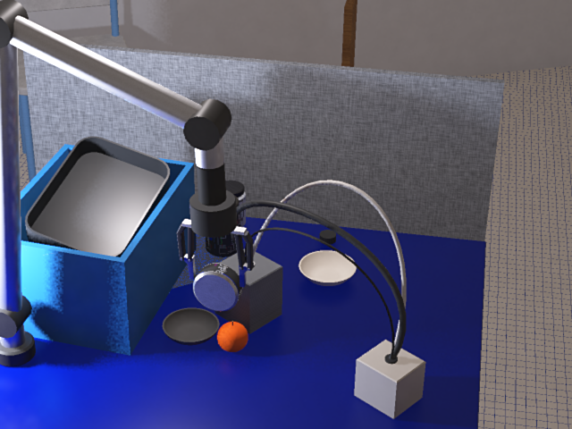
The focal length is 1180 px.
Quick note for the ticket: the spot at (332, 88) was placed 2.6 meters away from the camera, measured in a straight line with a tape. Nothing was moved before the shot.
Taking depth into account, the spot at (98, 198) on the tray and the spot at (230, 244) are 0.29 meters apart.
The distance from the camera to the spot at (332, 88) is 2.6 meters.
